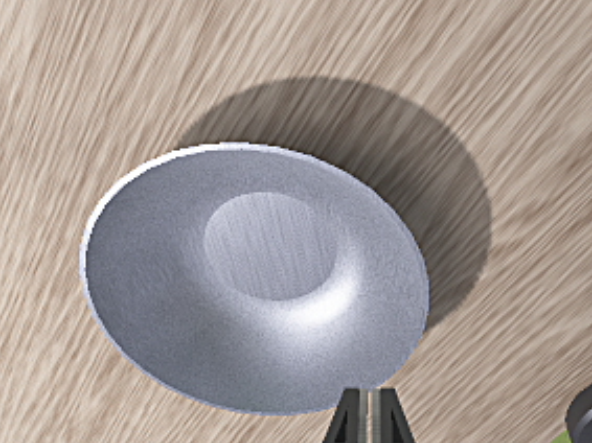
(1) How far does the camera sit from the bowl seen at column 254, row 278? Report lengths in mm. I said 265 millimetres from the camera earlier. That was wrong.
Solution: ~360 millimetres
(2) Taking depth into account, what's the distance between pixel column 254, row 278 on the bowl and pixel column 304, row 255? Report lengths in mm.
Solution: ~36 millimetres
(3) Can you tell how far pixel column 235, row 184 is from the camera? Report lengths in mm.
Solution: ~323 millimetres
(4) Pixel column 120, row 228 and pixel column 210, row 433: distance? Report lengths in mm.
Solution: ~208 millimetres
